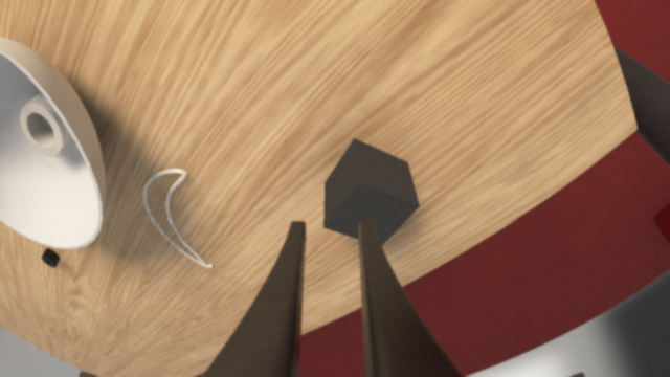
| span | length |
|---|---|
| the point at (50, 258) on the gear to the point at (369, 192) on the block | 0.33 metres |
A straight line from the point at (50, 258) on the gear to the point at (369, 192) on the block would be 0.33 metres long.
